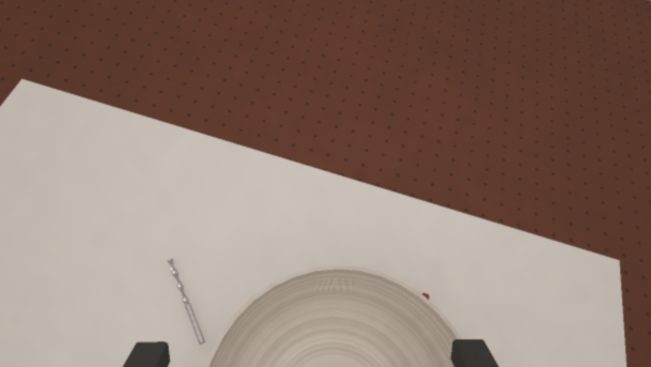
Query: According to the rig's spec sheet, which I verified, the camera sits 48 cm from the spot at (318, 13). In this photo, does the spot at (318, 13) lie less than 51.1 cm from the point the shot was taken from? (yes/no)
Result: yes
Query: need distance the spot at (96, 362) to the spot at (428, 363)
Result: 22 cm
